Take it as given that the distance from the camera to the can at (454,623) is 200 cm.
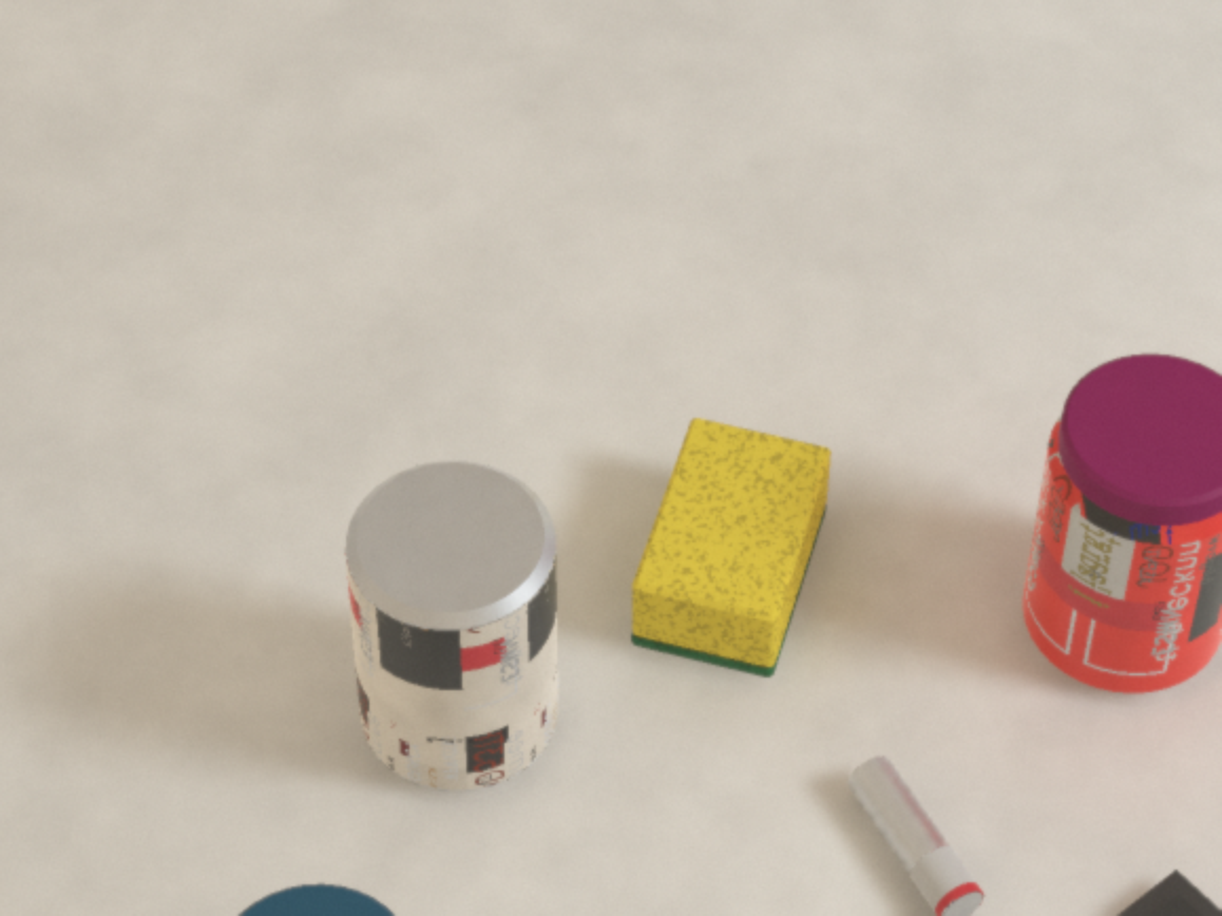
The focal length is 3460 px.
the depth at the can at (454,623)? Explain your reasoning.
Distance ≈ 200.0 cm, as given
No estimate is needed, so the answer is 200.0 cm.
